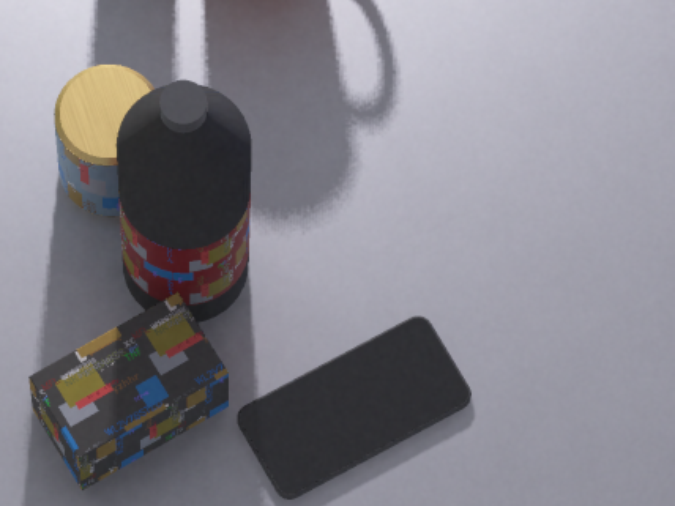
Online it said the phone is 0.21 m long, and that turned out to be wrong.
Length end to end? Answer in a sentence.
It's about 0.15 m long.
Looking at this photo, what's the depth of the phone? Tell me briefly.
3 m from the camera.
